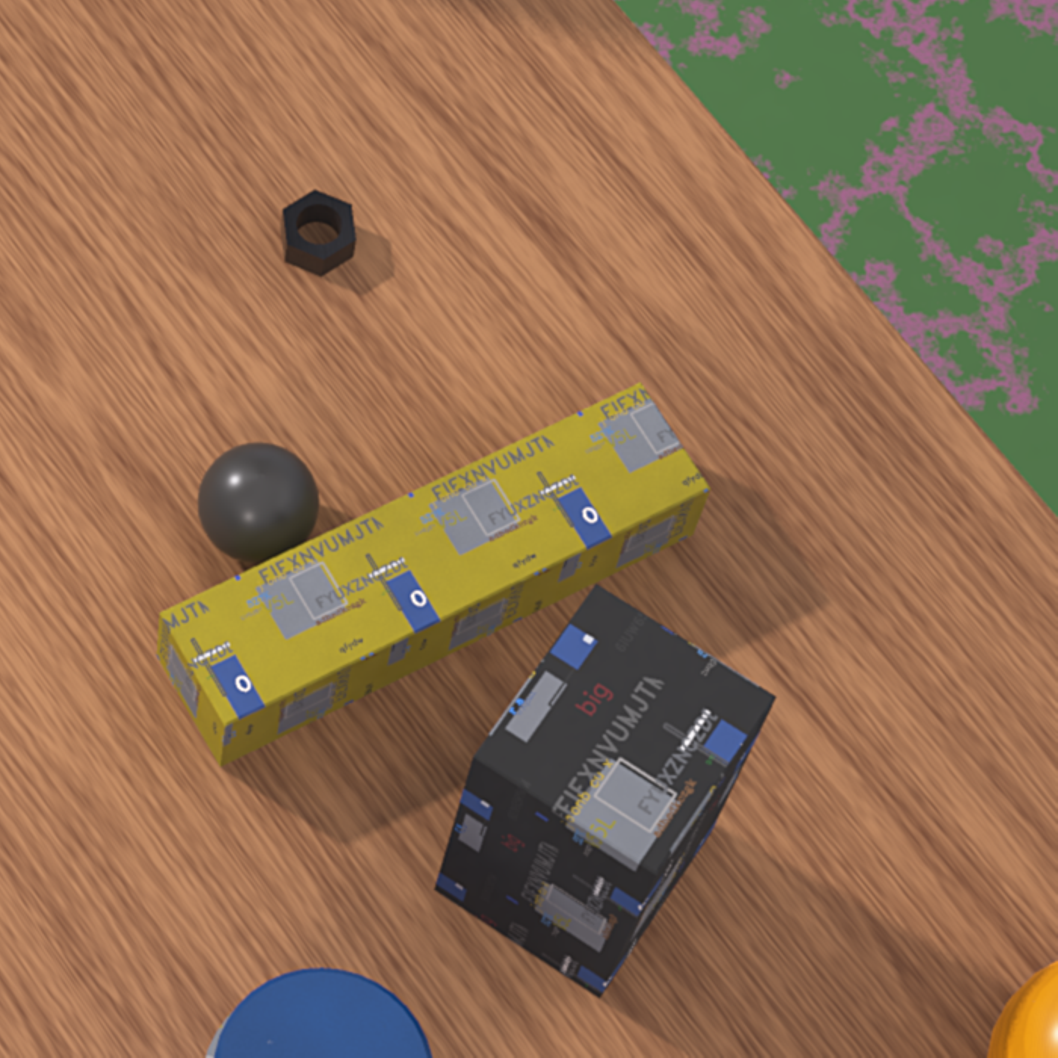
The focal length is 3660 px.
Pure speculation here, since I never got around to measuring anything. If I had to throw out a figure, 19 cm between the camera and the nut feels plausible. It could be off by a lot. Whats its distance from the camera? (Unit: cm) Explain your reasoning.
Physical size ≈ 2.7 cm
Endpoints: (281, 237), (355, 228)
Apparent size = √((355 - 281)² + (237 - 228)²) = 75 px
Depth = focal length × physical size / apparent size = 3660 × 2.7 / 75 = 131.8 cm
